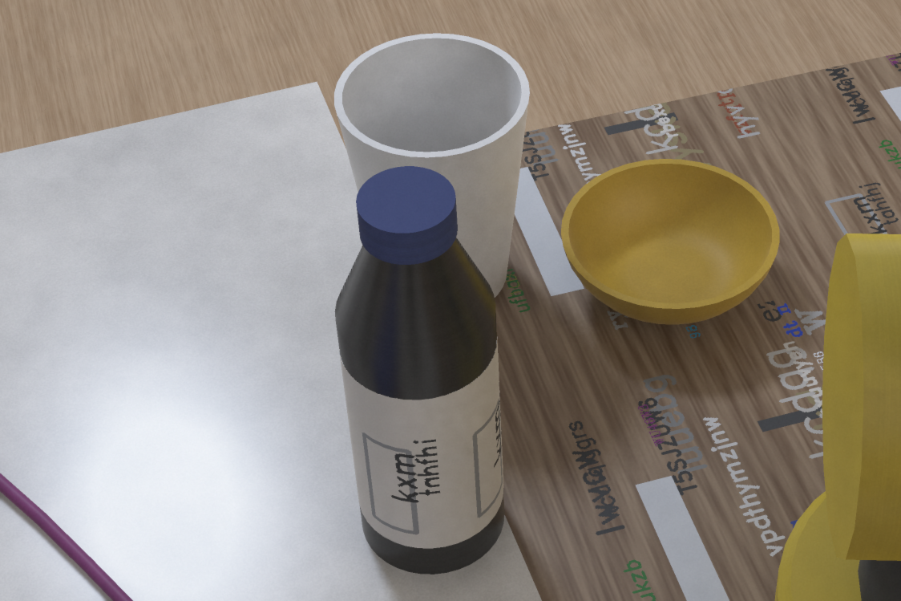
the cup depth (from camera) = 73.8 centimetres
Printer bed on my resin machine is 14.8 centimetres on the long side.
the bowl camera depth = 76.9 centimetres
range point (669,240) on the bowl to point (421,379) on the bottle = 21.3 centimetres
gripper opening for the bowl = 8.5 centimetres
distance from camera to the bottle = 58.2 centimetres
